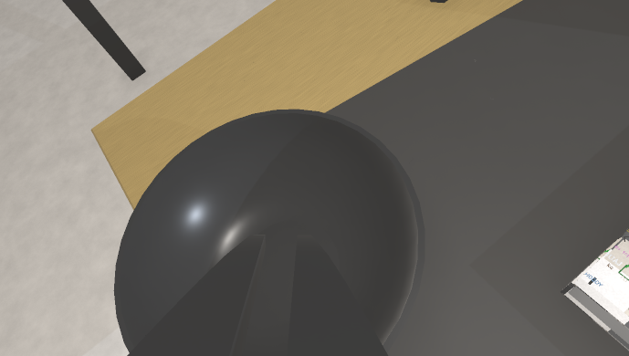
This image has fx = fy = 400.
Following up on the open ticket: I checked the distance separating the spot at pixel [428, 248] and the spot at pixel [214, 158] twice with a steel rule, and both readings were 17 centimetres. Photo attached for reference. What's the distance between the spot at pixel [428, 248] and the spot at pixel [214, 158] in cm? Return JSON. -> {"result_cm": 17}
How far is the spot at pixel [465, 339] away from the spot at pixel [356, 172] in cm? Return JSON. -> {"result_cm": 12.6}
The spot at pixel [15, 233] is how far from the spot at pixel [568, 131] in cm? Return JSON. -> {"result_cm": 164.5}
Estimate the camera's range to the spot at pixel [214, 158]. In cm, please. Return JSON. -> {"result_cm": 30.2}
